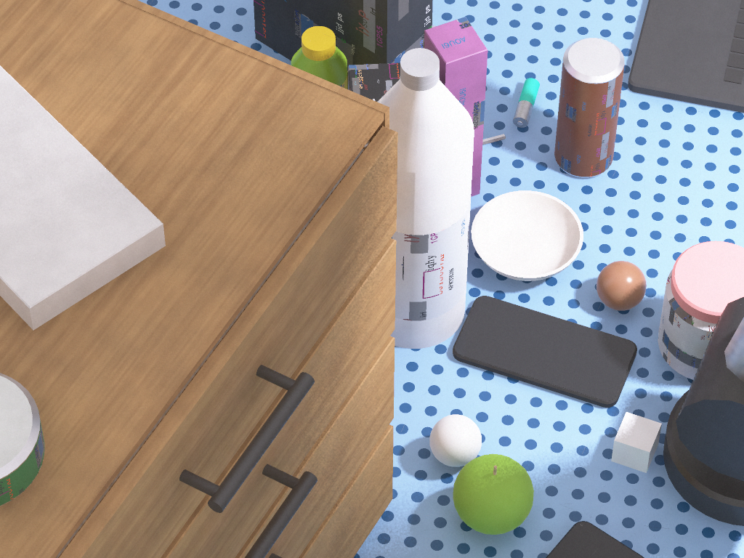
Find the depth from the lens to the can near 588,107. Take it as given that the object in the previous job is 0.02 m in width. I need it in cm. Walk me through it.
Actual size ≈ 5.3 cm
Edge pixels: (559, 104), (618, 111)
Size in the image = √((618 − 559)² + (111 − 104)²) = 59 px
Focal length ≈ 2490 px
Depth = focal length × actual size ÷ size in the image = 2490 × 5.3 ÷ 59 = 223.7 cm
